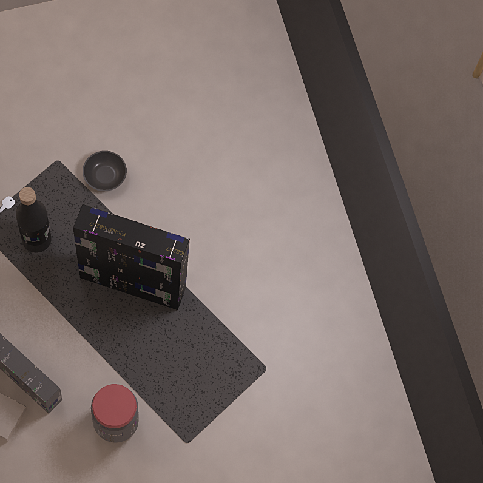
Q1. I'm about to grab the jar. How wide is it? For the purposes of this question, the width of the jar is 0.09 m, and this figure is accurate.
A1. 0.09 m

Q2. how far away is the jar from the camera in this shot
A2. 2.63 m

